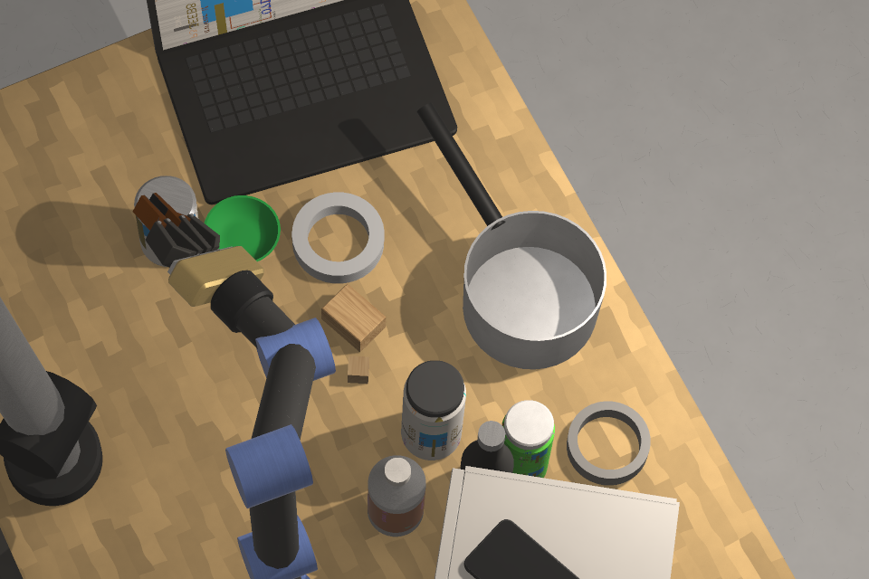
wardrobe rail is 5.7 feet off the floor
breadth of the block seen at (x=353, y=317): 0.2 feet.
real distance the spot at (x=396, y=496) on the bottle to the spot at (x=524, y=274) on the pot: 1.2 feet.
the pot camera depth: 10.4 feet.
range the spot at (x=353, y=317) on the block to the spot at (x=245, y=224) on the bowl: 0.6 feet.
